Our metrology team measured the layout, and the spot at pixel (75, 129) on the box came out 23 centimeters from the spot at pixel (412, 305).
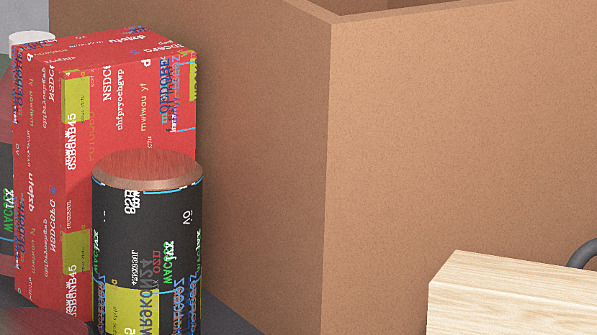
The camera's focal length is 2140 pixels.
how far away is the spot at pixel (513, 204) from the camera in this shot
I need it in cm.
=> 132
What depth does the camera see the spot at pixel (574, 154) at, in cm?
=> 133
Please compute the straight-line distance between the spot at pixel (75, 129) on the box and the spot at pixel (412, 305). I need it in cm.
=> 23
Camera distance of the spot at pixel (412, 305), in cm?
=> 130
